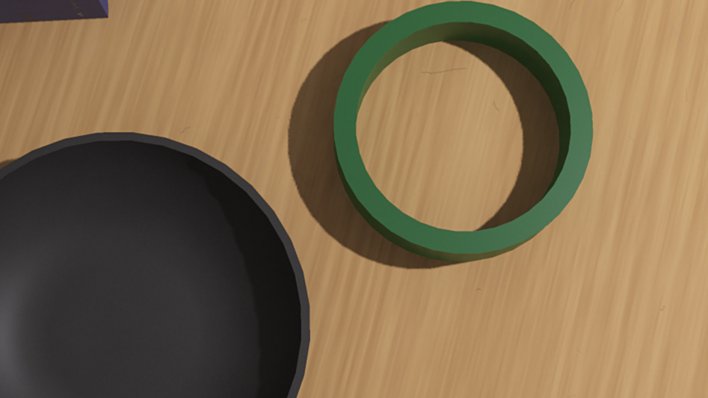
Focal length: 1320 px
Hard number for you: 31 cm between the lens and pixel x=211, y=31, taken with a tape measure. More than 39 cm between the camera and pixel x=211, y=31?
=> No.
